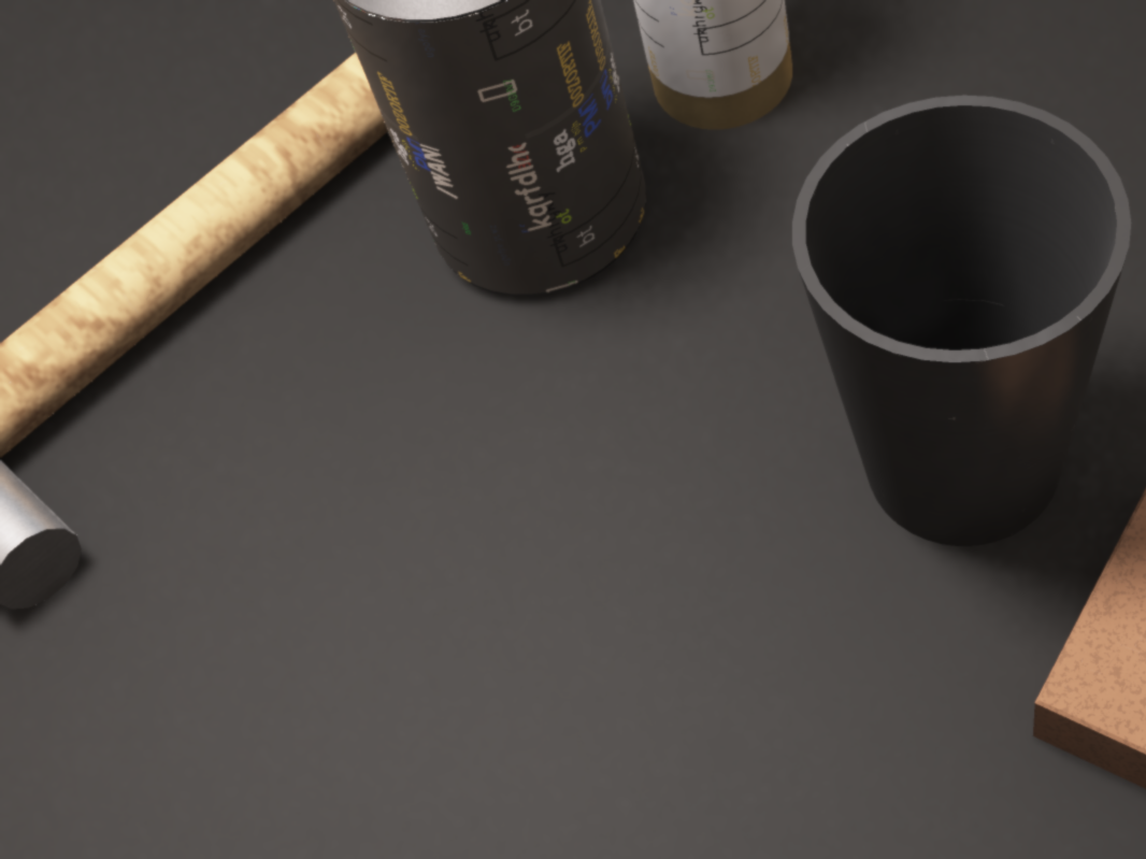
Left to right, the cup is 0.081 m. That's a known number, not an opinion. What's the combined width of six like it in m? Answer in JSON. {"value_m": 0.486}
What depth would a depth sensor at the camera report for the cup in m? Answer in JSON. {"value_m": 0.538}
